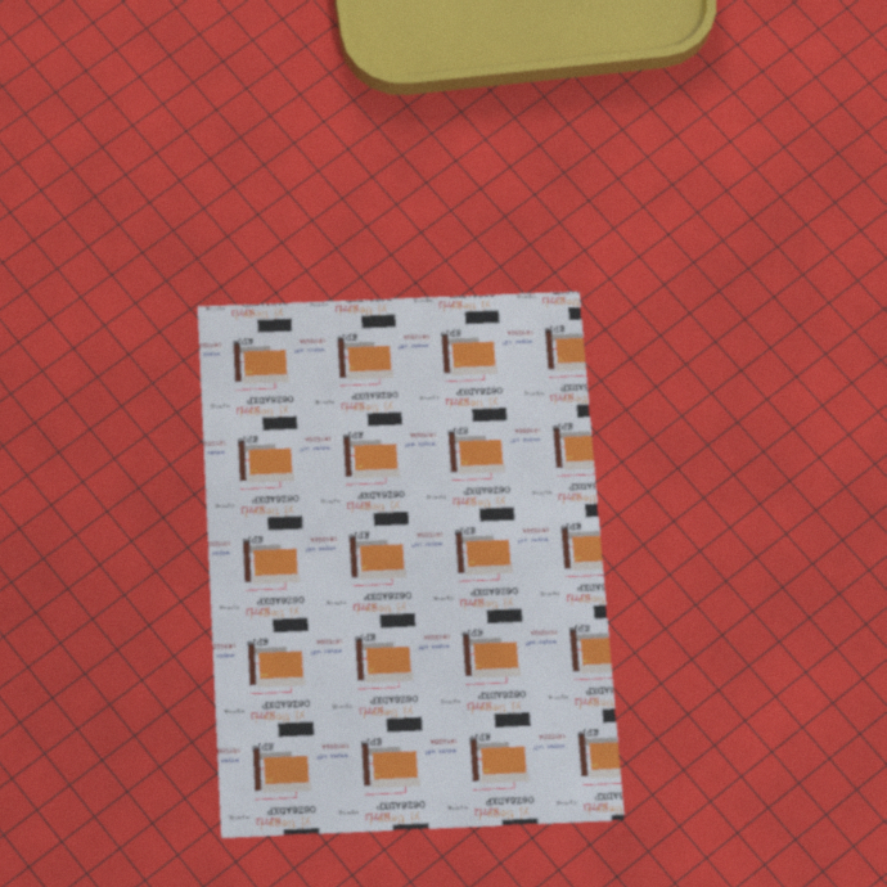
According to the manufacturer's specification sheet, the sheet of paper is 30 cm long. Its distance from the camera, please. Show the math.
Physical span = 30.0 cm (your figure)
Endpoints: (399, 299), (422, 828)
Apparent span = sqrt((422 - 399)^2 + (828 - 299)^2) = 529 px
Focal length: about 3310 px
Depth = focal length * physical span / apparent span = 3310 * 30.0 / 529 = 187.7 cm
